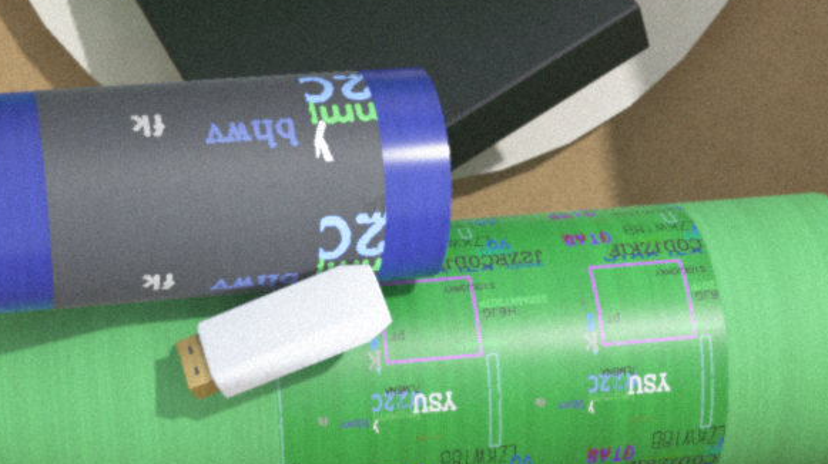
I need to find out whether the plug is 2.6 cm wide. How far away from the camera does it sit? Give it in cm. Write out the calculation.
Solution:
True size ≈ 1.8 cm
Edges: (266, 295), (296, 369)
Apparent size = √((296 - 266)² + (369 - 295)²) = 80 px
Focal length ≈ 1730 px
Depth = focal length · true size / apparent size = 1730 · 1.8 / 80 = 38.9 cm
